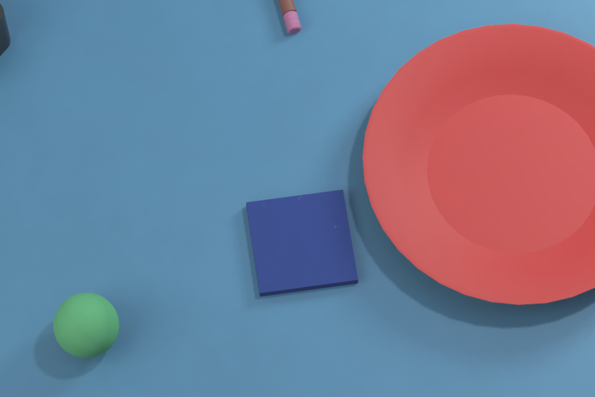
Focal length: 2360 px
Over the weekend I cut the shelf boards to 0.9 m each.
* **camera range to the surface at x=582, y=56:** 1.6 m
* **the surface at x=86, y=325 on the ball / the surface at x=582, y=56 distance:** 0.4 m
